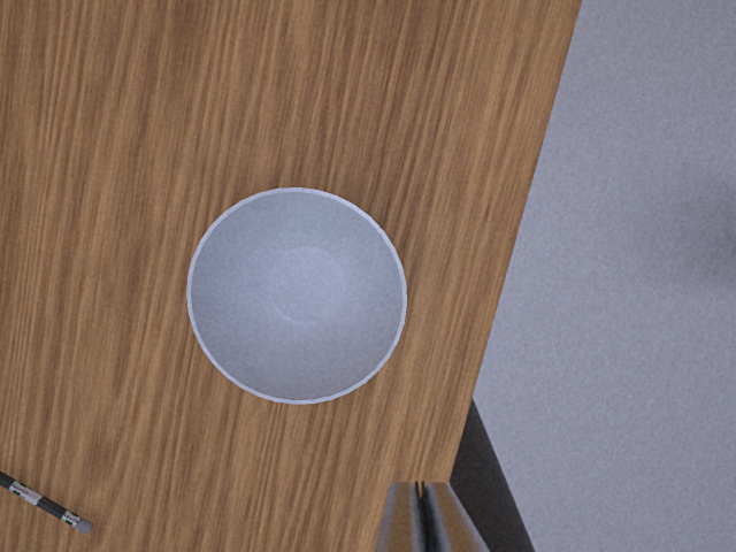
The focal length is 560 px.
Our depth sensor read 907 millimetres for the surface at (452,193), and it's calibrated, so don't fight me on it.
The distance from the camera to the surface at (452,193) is 907 millimetres.
